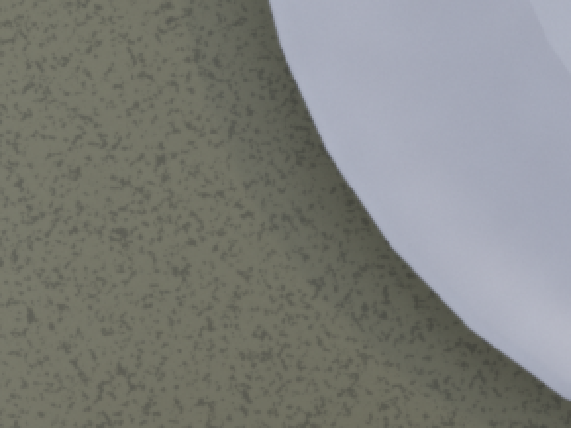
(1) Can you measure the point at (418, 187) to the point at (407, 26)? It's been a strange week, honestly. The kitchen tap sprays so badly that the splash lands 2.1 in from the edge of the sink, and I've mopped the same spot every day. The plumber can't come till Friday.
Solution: 1.3 in
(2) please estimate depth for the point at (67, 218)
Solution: 8.2 in
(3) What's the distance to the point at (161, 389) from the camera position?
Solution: 8.1 in
